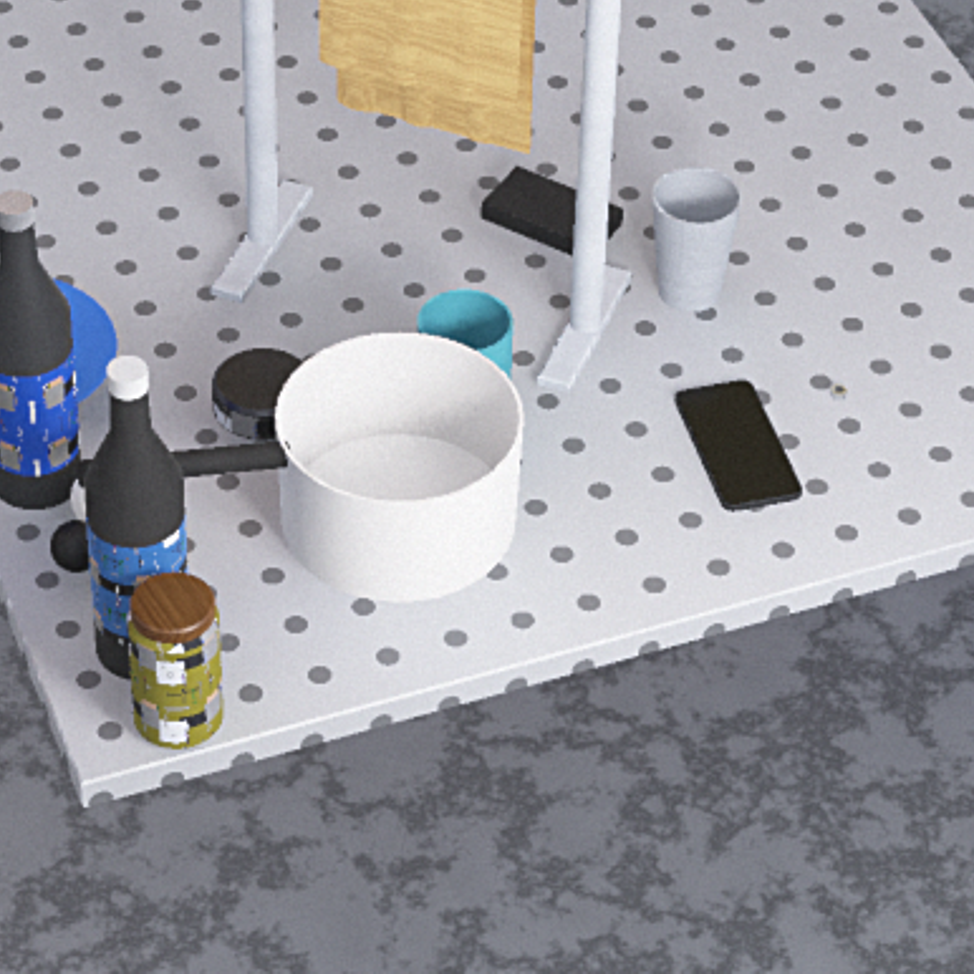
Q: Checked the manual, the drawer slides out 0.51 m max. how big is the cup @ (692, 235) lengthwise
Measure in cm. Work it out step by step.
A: Depth ≈ 319.3 cm
Edge pixels: (696, 167), (696, 311)
Size in the image = 311 - 167 = 144 px
Focal length ≈ 3650 px
True size = depth × size in the image / focal length = 319.3 × 144 / 3650 = 12.6 cm
